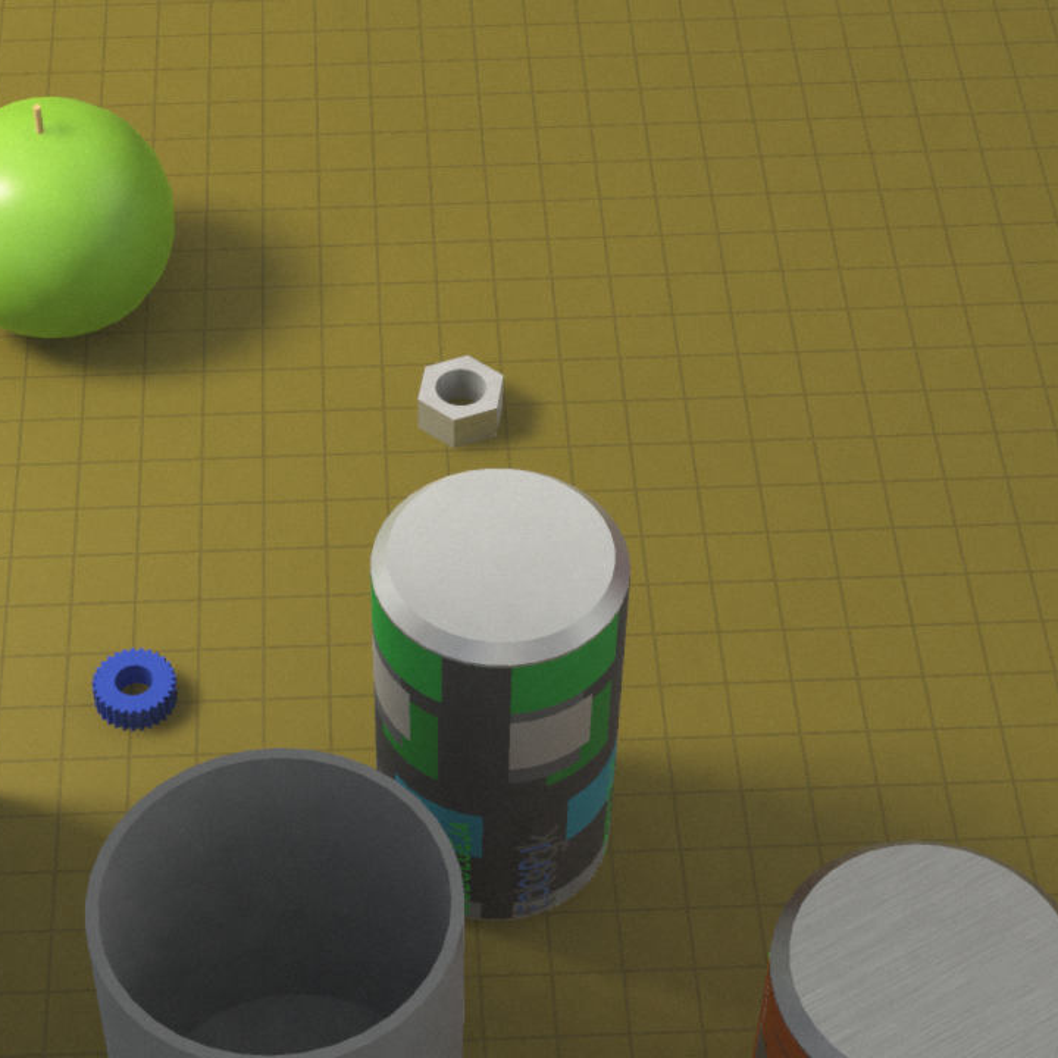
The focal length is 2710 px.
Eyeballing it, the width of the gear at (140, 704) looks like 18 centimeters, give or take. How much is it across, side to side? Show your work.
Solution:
Distance: about 80.2 cm
Endpoints: (95, 695), (175, 683)
Apparent span = sqrt((175 - 95)^2 + (695 - 683)^2) = 81 px
Real span = distance * apparent span / focal length = 80.2 * 81 / 2710 = 2.4 cm
